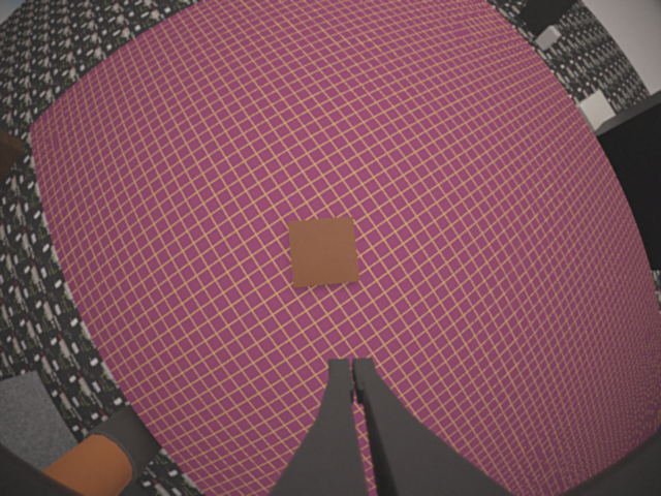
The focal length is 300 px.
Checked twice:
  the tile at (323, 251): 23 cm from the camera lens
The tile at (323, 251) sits 23 cm from the camera.
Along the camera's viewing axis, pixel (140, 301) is 21.5 cm out.
